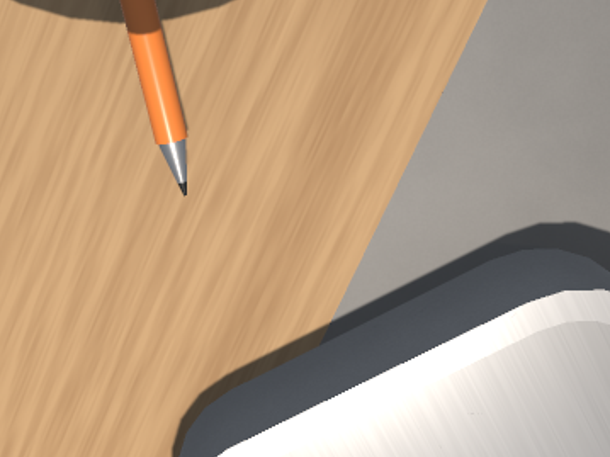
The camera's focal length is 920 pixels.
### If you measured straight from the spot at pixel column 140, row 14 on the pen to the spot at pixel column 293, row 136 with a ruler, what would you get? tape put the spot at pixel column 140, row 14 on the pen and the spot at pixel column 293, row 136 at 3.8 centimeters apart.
3.8 centimeters

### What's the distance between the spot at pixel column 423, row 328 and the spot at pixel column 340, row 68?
5.2 centimeters

